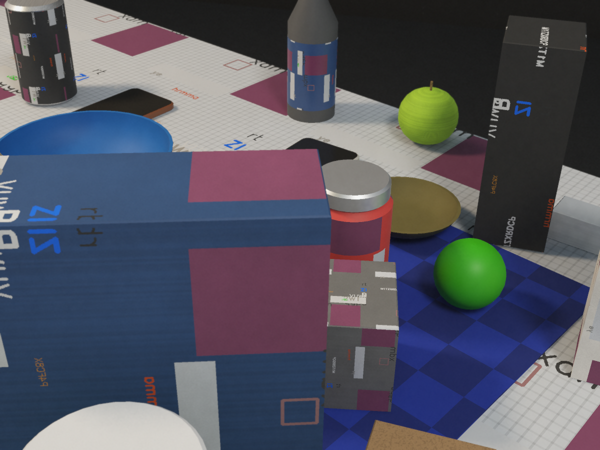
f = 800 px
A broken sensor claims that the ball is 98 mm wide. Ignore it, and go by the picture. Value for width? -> About 55 mm
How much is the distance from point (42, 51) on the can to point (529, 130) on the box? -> About 570 mm
